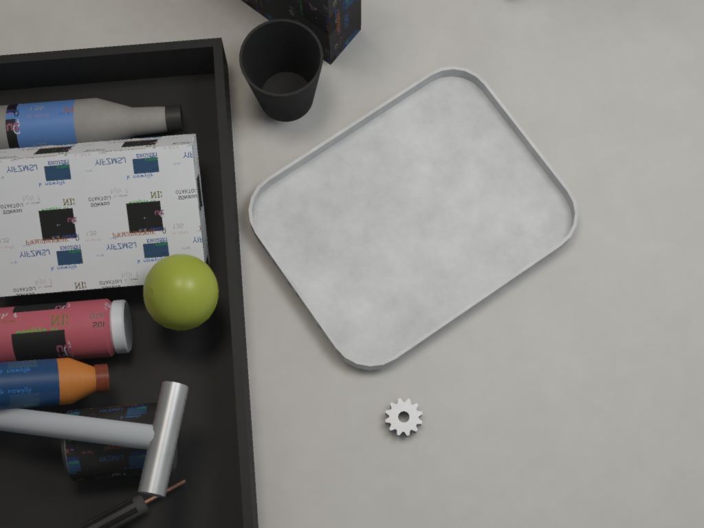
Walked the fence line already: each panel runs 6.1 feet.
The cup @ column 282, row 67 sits 4.8 feet from the camera.
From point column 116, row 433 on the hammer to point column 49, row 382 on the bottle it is 0.3 feet.
